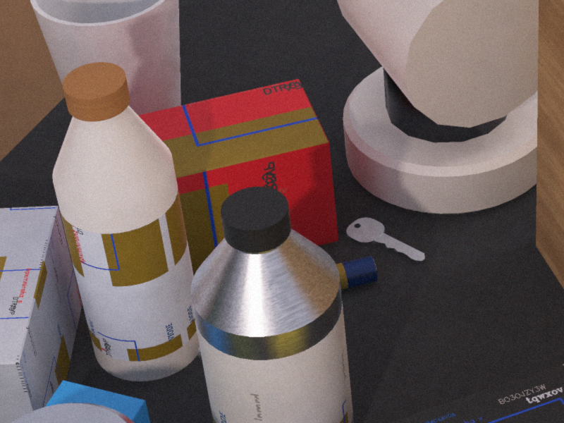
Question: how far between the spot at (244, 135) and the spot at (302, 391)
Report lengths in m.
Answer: 0.19 m

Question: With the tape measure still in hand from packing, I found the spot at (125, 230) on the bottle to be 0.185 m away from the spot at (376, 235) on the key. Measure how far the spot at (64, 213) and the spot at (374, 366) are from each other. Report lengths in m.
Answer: 0.18 m

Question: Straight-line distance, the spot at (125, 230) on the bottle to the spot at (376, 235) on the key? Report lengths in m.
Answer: 0.185 m

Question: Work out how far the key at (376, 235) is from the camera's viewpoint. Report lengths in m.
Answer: 0.878 m

